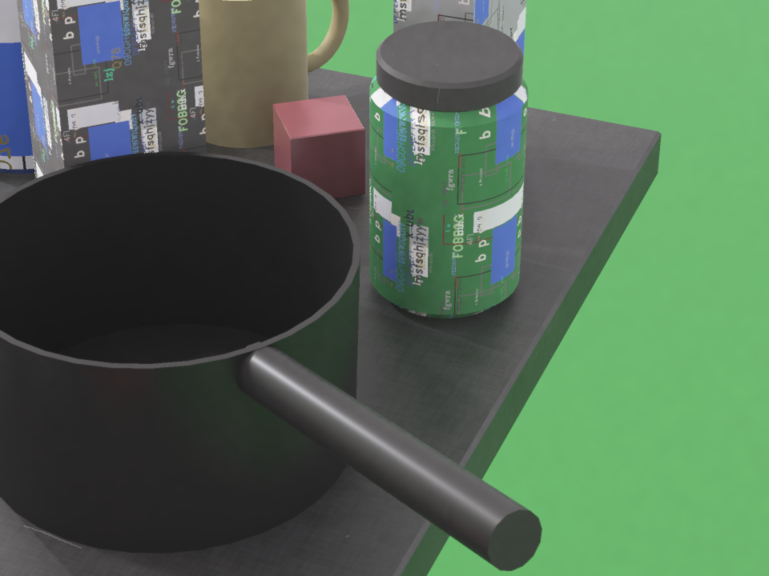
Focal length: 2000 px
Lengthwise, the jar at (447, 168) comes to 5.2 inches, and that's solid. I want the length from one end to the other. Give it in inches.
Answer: 5.2 inches
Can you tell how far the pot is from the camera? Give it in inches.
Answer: 28.9 inches
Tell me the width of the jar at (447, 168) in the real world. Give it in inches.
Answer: 2.7 inches
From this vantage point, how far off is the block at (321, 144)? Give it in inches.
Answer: 38.3 inches
